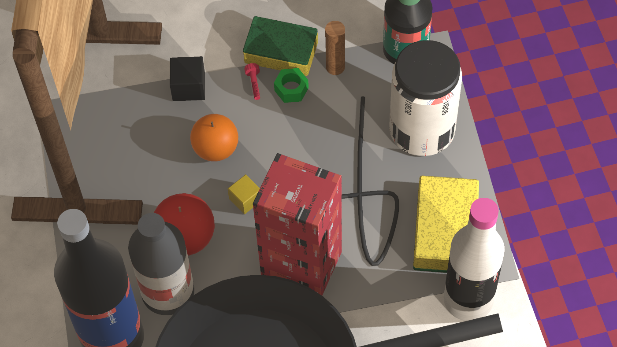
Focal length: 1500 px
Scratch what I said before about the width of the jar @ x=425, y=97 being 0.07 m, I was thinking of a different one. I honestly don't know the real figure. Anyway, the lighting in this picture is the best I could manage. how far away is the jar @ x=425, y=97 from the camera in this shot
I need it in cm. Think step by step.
Actual span ≈ 8.2 cm
Edge pixels: (391, 96), (459, 99)
Span in the image = sqrt((459 - 391)^2 + (99 - 96)^2) = 68 px
Depth = focal length * actual span / span in the image = 1500 * 8.2 / 68 = 180.9 cm
